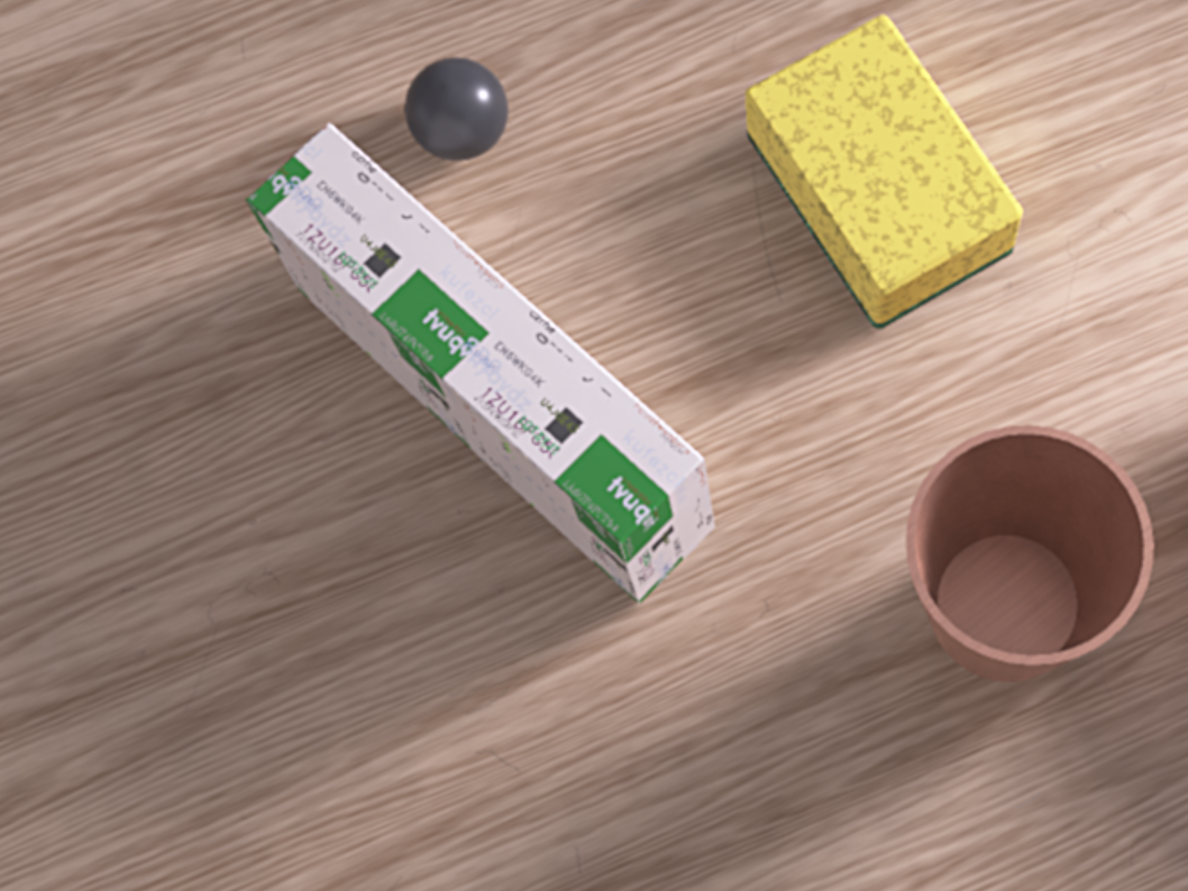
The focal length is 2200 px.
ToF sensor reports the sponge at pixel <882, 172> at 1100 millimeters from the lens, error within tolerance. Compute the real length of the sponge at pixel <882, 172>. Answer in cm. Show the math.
Distance = 110.0 cm (from the question)
Opposite edges: (807, 57), (957, 284)
Size in pixels = √((957 - 807)² + (284 - 57)²) = 272 px
Real size = distance × size in pixels / focal length = 110.0 × 272 / 2200 = 13.6 cm
